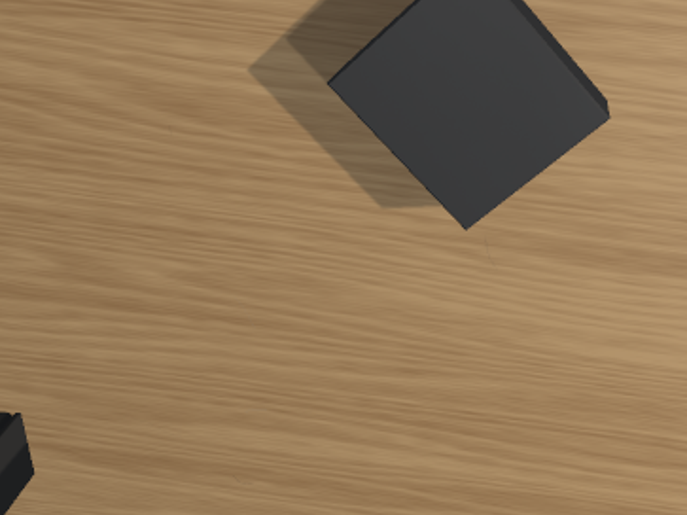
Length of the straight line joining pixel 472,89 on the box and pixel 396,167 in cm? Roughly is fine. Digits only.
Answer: 5
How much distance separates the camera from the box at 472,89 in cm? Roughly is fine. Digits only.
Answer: 25
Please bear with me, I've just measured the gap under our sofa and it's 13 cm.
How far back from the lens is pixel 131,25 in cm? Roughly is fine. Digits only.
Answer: 29
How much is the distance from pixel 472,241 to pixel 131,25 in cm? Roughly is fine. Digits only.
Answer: 14
